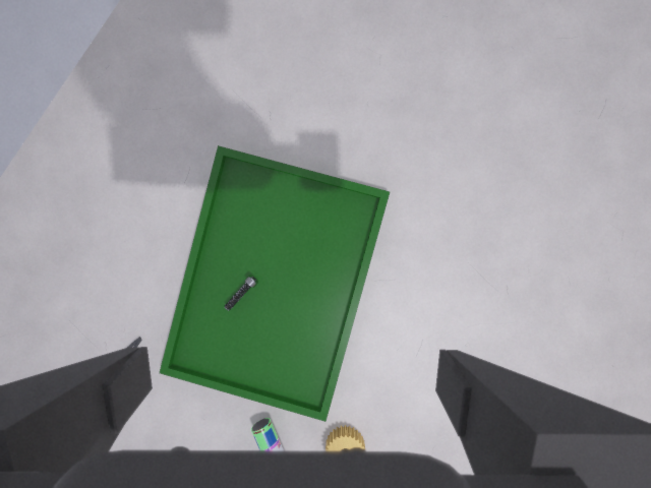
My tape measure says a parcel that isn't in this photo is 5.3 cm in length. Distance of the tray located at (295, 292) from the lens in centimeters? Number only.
33.8
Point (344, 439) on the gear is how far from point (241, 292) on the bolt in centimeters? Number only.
17.8
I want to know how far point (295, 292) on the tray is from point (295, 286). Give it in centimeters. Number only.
0.6
